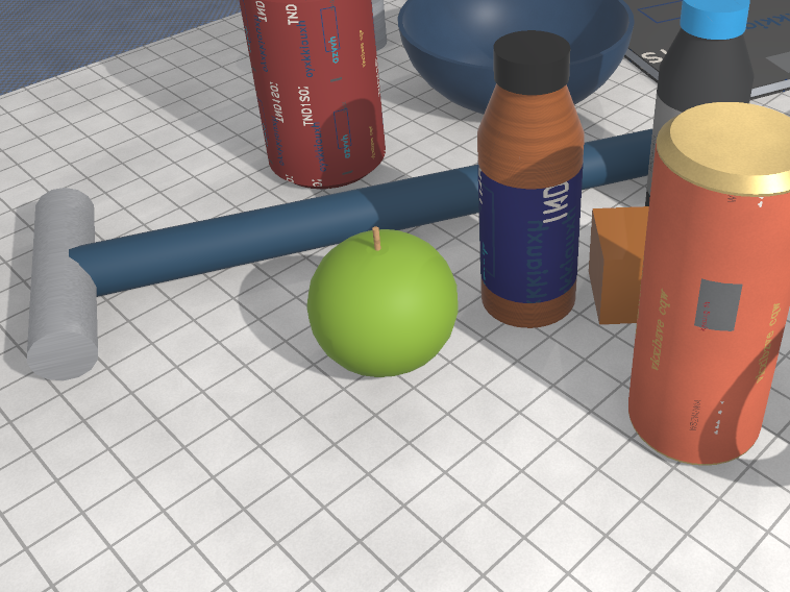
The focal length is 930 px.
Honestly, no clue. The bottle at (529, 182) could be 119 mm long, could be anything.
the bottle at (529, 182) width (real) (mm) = 43
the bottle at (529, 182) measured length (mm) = 133
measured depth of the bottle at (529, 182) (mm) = 374
